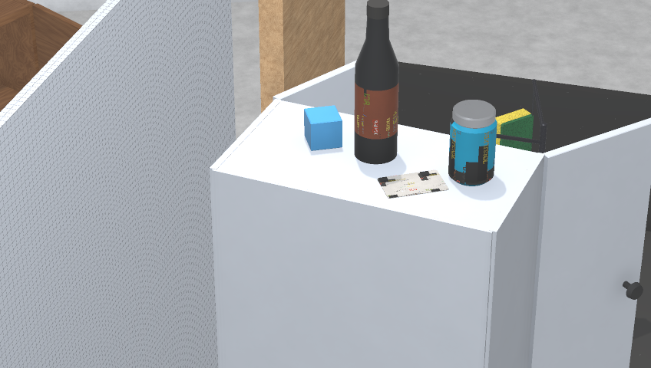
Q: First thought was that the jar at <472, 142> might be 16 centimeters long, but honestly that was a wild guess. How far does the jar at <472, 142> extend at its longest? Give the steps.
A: Distance from the camera: about 220.7 cm
Opposite edges: (470, 186), (474, 100)
Span in the image = sqrt((474 - 470)^2 + (186 - 100)^2) = 86 px
Focal length: about 1650 px
Real span = distance from the camera * span in the image / focal length = 220.7 * 86 / 1650 = 11.5 cm
